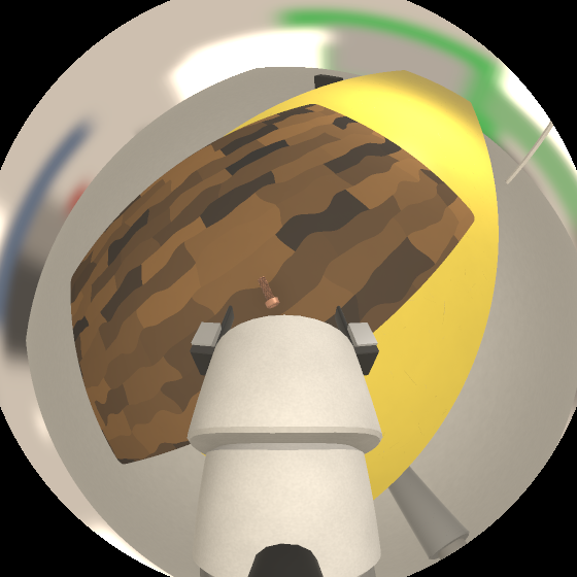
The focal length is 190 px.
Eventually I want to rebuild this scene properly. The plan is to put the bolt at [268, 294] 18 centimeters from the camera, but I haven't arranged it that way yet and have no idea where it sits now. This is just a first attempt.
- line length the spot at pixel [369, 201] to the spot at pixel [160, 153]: 253.1 centimeters
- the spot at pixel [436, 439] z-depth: 59.6 centimeters
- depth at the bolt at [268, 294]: 17.4 centimeters
